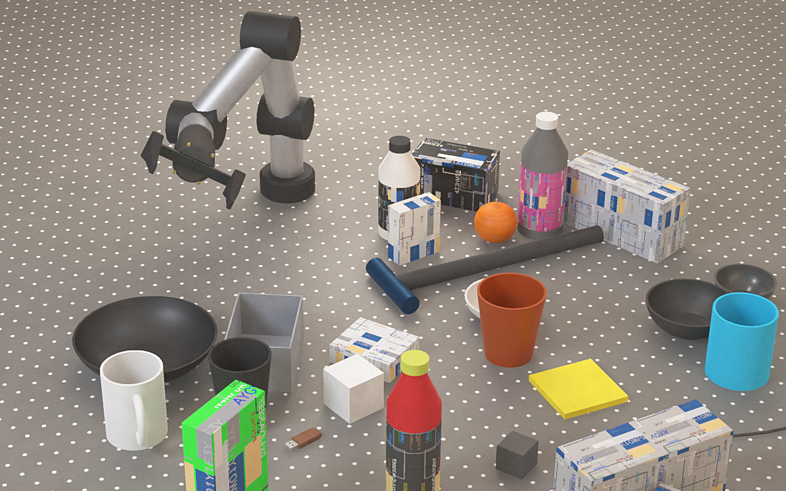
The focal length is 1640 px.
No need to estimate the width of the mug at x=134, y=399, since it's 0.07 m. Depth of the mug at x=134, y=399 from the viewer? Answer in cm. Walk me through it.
Real size = 7.0 cm (as stated)
Opposite edges: (103, 402), (164, 398)
Size in pixels = √((164 - 103)² + (402 - 398)²) = 61 px
Distance = focal length · real size / size in pixels = 1640 · 7.0 / 61 = 188.2 cm
